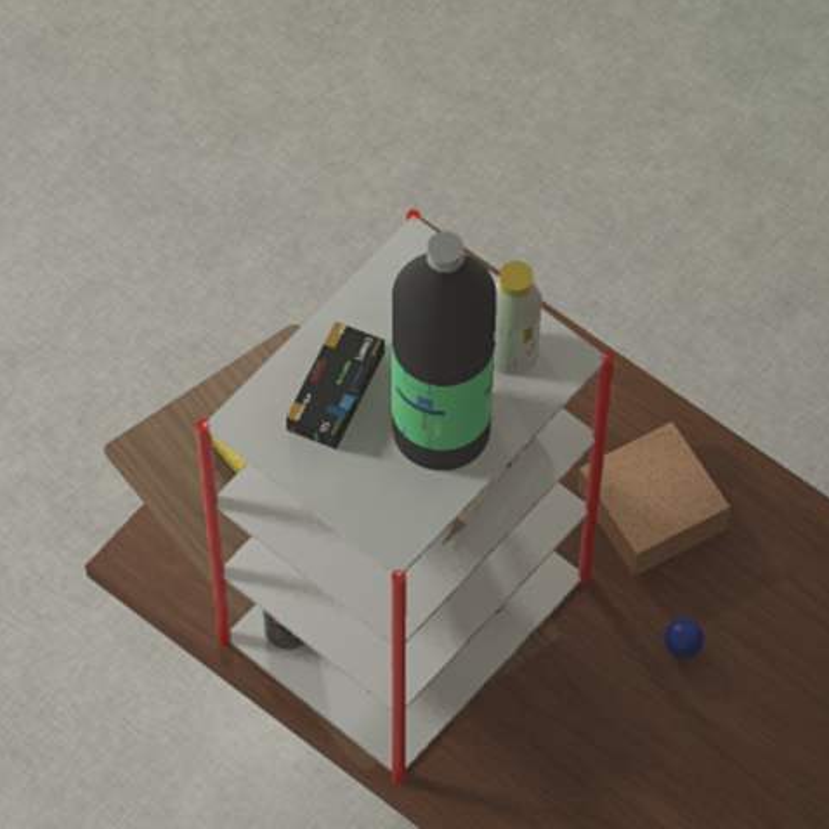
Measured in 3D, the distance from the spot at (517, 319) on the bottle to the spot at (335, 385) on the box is 0.18 m.
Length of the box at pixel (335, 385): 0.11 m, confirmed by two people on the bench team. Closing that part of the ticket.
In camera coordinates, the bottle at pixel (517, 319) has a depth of 3.08 m.
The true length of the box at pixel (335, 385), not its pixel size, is 0.11 m.
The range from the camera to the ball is 3.49 m.
